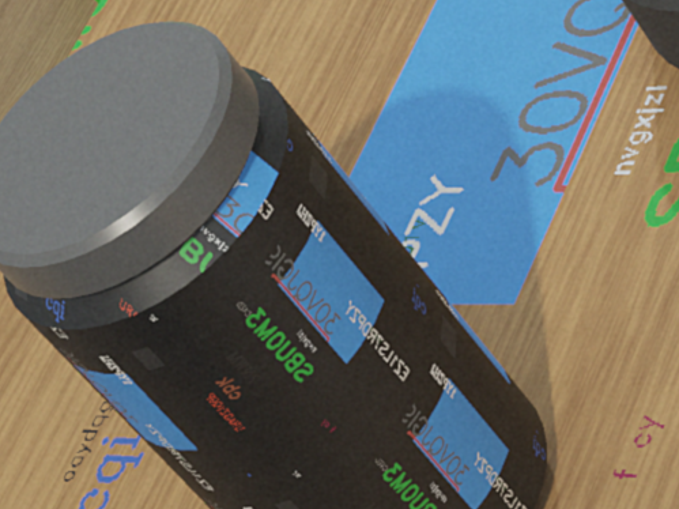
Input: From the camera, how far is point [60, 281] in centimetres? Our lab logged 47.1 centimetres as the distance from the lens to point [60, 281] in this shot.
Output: 47.1 centimetres
